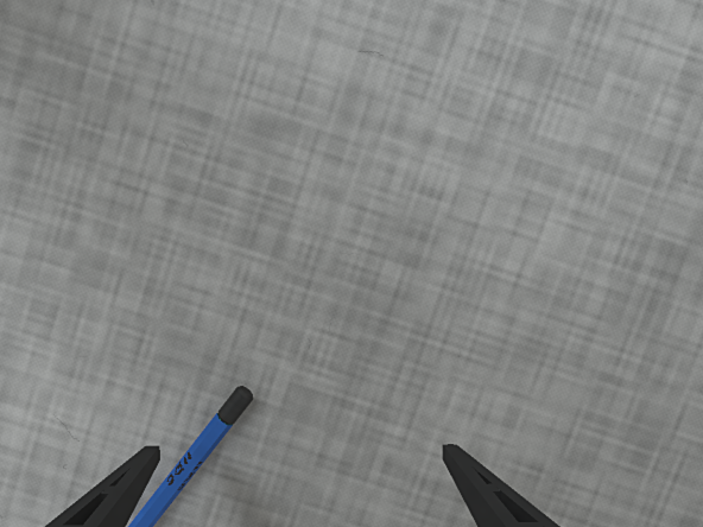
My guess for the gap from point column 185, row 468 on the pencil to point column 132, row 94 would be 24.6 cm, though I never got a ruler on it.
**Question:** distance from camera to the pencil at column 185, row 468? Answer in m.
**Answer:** Around 0.167 metres.

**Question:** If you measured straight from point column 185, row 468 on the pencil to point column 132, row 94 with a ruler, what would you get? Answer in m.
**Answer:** roughly 0.131 metres

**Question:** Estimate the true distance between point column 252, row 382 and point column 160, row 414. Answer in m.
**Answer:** Approximately 0.035 metres.

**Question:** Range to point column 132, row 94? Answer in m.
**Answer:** The camera is 0.162 metres from point column 132, row 94.

